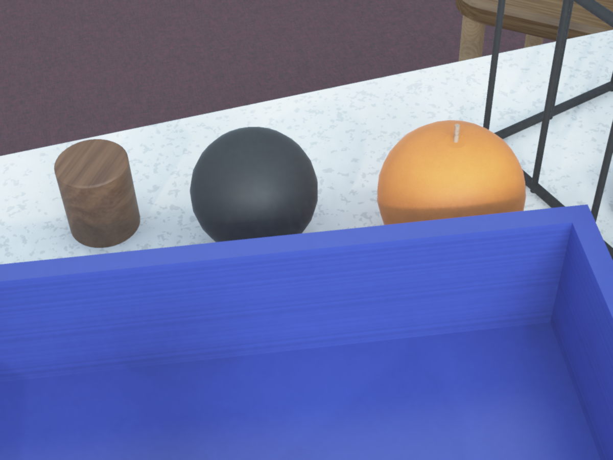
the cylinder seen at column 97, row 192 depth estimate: 542 mm
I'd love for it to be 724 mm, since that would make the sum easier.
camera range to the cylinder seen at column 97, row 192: 542 mm
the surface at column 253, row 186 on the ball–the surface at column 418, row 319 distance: 106 mm
